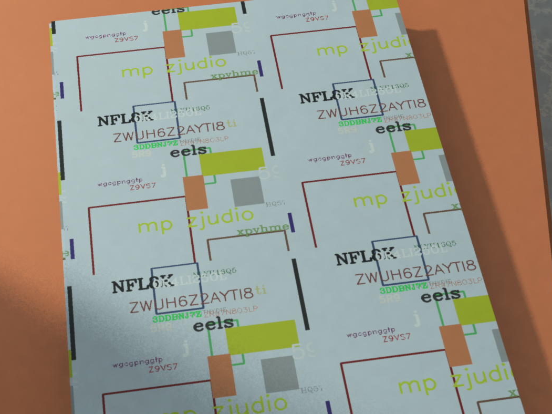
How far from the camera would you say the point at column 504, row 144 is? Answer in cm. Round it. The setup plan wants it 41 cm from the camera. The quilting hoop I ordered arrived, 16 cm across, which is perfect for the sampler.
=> Roughly 49 cm from the viewpoint.
